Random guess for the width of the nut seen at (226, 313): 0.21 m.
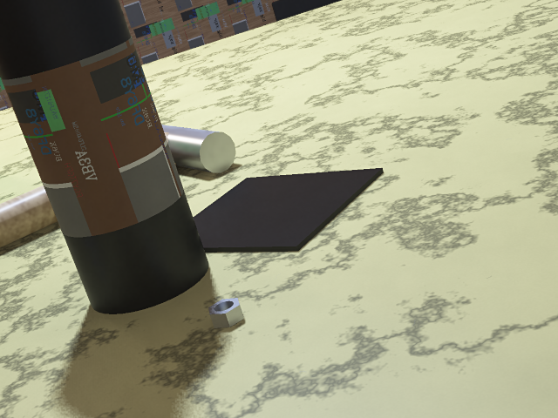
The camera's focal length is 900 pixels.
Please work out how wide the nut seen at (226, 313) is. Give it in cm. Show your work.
Distance ≈ 36.9 cm
Endpoints: (211, 318), (240, 308)
Span in pixels = sqrt((240 - 211)^2 + (318 - 308)^2) = 31 px
Physical span = distance * span in pixels / focal length = 36.9 * 31 / 900 = 1.3 cm
